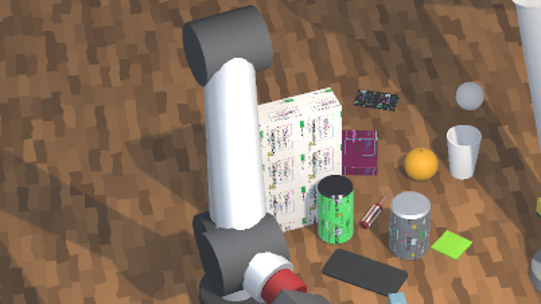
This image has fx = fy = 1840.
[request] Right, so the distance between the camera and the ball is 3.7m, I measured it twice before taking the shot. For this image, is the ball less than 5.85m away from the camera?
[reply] yes
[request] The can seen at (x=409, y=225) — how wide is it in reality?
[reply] roughly 0.07m
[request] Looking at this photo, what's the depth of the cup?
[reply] roughly 3.53m
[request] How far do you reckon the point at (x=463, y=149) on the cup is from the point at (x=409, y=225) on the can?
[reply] roughly 0.25m
